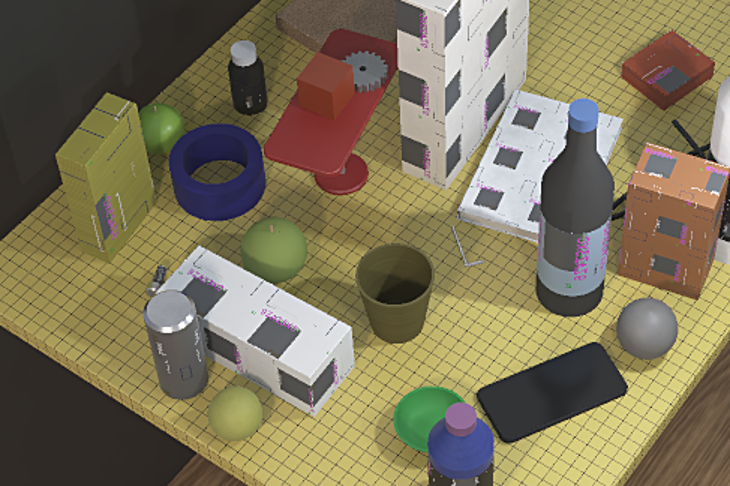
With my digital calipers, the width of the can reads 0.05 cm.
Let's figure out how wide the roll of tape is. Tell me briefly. About 0.1 m across.
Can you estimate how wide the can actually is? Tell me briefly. About 0.05 m, going by the photo. Is 0.05 cm a typo?
